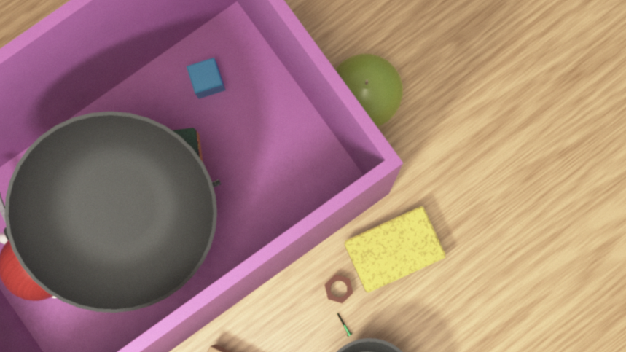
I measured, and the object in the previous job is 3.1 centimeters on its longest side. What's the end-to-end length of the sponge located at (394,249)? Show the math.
Distance ~ 96.1 cm
Opposite edges: (355, 267), (434, 231)
Size in pixels = sqrt((434 - 355)**2 + (267 - 231)**2) = 87 px
Focal length ~ 990 px
Actual size = distance * size in pixels / focal length = 96.1 * 87 / 990 = 8.4 cm
